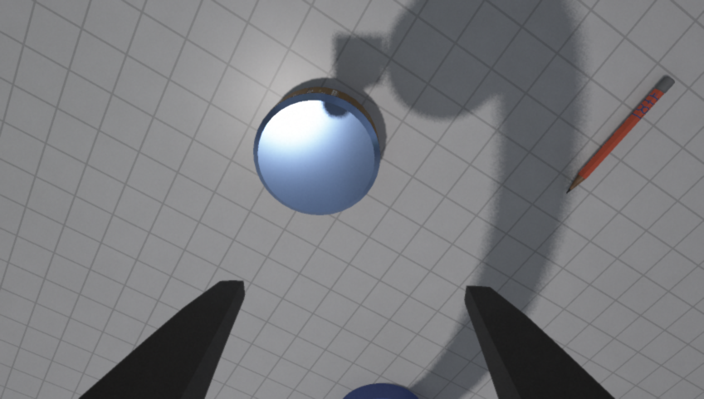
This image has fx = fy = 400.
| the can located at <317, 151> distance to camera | 26.2 cm |
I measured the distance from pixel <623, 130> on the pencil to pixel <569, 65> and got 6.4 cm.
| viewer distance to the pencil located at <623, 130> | 29.1 cm |
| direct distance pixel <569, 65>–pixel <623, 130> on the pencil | 6.4 cm |
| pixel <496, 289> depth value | 35.8 cm |
